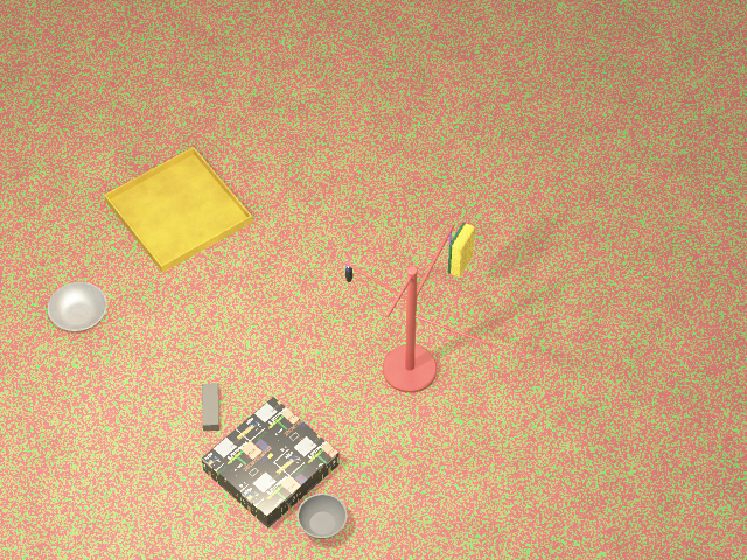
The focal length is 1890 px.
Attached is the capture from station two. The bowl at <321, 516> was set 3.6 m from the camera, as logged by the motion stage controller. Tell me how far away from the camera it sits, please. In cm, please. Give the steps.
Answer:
Distance from the camera = 360.0 cm (as stated)
So the depth is 360.0 cm.
